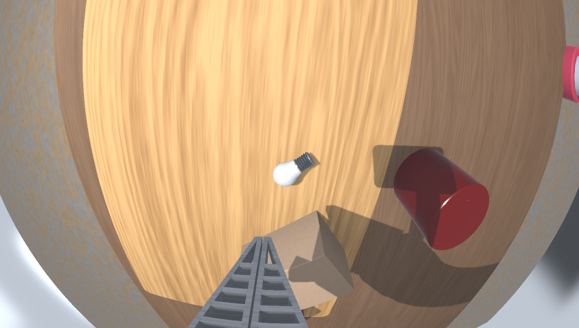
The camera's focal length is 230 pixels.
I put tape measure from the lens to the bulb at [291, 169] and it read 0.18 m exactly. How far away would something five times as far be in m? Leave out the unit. 0.9
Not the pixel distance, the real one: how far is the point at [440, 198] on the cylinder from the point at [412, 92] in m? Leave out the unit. 0.092
